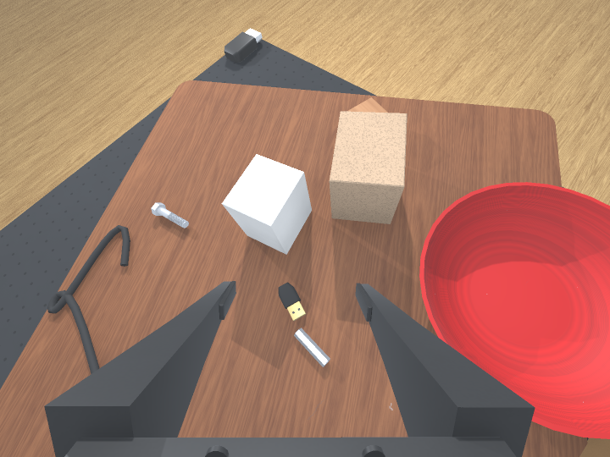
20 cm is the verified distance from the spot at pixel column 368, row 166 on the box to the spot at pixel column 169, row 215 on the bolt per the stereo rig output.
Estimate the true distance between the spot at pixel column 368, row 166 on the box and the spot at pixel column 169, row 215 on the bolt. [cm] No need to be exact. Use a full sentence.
The straight-line distance between the spot at pixel column 368, row 166 on the box and the spot at pixel column 169, row 215 on the bolt is 20 cm.
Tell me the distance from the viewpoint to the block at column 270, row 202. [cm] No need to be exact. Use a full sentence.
Measured from the camera, the block at column 270, row 202 is 21 cm away.
